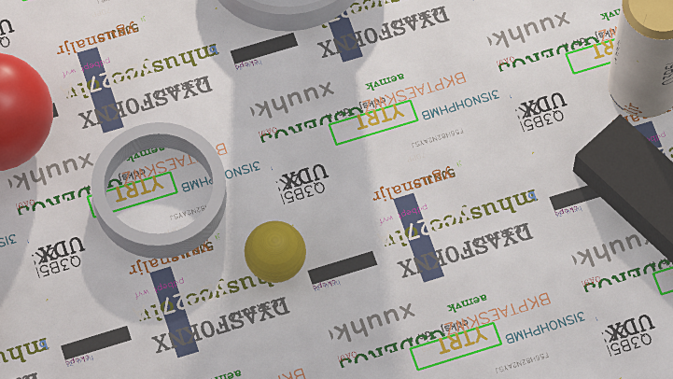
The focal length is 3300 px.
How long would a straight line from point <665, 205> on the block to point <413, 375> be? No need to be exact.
roughly 0.2 meters
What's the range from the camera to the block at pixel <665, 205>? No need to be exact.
roughly 2.3 meters
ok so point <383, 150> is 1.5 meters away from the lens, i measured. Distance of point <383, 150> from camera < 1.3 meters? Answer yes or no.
no
